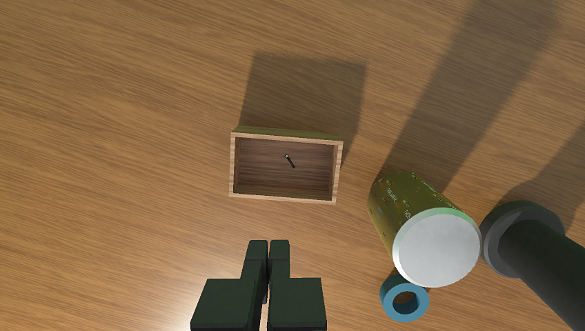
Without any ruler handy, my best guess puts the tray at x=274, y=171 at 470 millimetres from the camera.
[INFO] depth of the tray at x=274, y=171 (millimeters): 371
